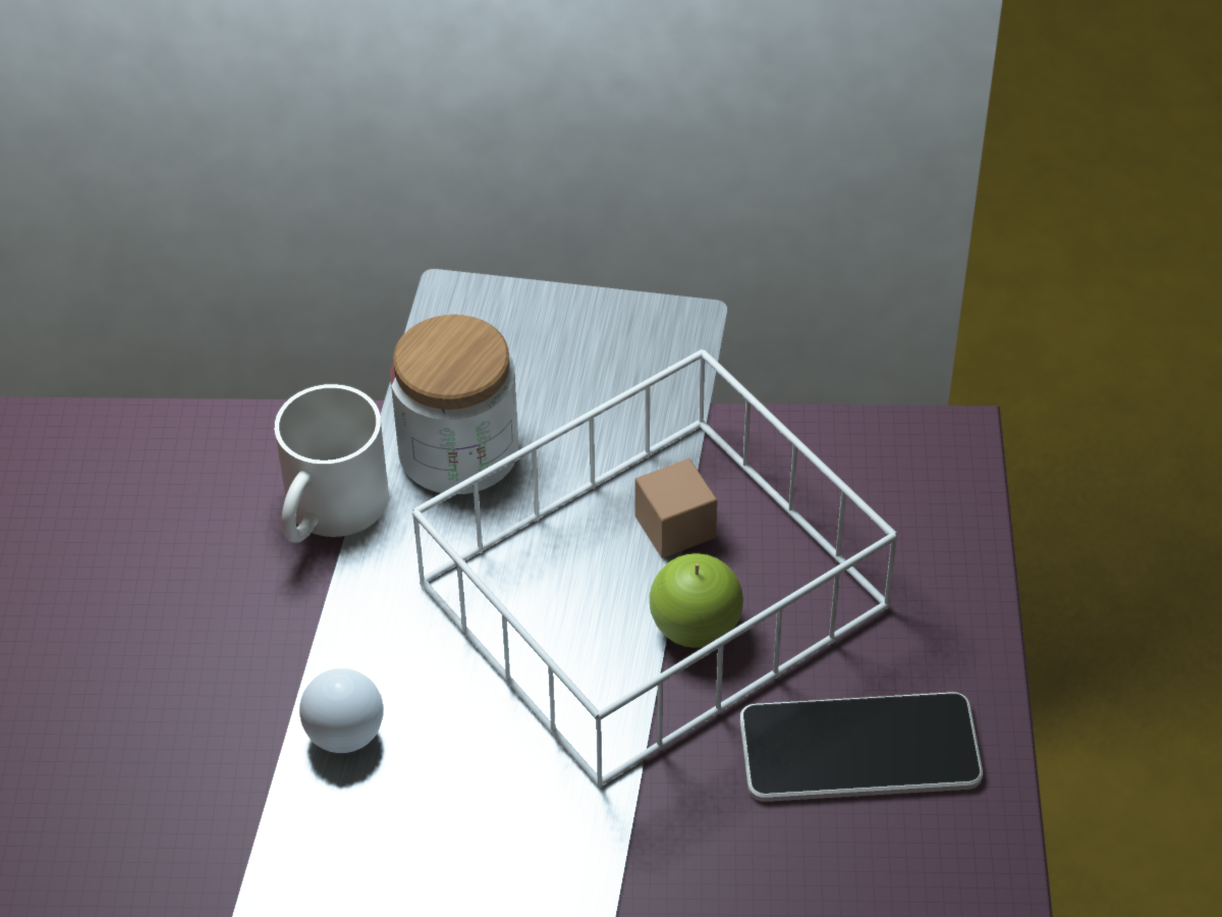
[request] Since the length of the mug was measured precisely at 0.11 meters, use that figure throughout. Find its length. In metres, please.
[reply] 0.11 meters
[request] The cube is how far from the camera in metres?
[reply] 1.85 meters
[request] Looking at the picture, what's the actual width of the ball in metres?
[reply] 0.06 meters
